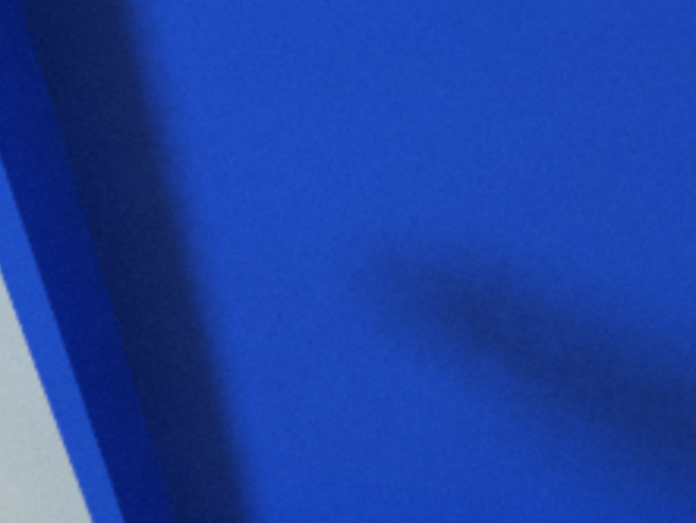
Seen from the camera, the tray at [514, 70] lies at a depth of 6.1 inches.
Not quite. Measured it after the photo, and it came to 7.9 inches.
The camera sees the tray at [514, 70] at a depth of 7.9 inches.
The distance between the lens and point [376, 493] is 11.2 inches.
